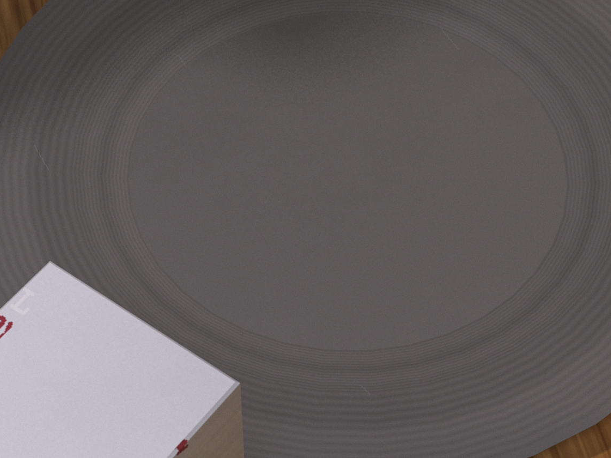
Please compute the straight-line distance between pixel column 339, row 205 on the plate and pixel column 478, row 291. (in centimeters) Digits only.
5.8
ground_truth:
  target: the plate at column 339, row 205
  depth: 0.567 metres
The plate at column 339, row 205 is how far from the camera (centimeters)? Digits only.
56.7
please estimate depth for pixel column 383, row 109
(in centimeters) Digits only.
59.4
